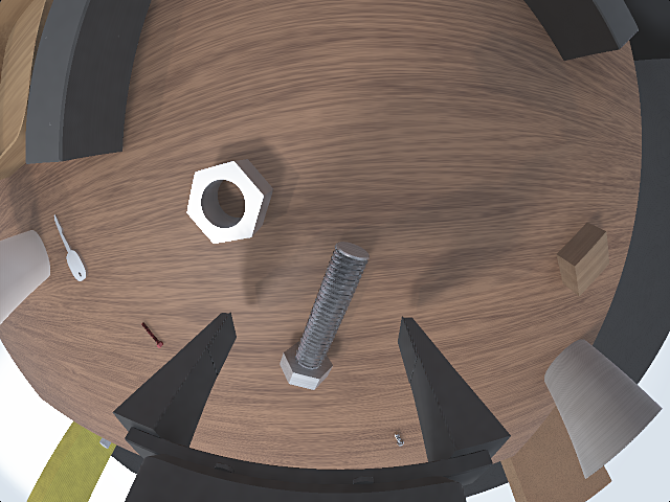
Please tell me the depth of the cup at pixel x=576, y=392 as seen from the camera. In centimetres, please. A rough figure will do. about 12 centimeters
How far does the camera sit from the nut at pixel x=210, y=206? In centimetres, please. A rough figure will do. about 11 centimeters
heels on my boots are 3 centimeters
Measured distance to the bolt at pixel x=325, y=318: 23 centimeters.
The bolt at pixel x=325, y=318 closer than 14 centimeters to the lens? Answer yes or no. no
